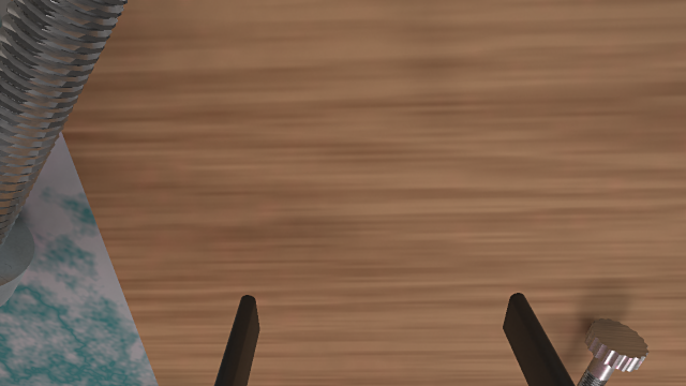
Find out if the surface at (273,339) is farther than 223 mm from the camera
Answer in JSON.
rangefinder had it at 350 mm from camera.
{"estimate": true}
